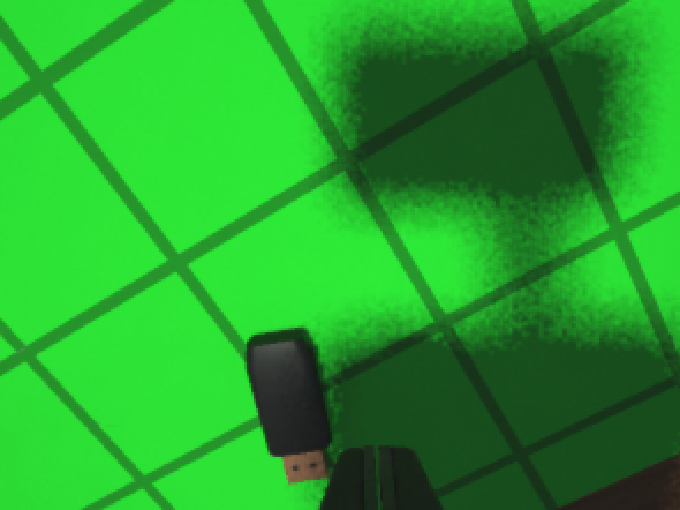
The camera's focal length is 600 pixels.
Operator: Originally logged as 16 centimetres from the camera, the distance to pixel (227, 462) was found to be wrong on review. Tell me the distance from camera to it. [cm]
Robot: 18.1 centimetres
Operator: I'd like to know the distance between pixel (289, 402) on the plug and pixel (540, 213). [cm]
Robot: 8.4 centimetres
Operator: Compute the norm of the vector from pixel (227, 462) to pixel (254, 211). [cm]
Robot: 8 centimetres
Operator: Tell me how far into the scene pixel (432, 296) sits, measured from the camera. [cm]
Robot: 16.3 centimetres
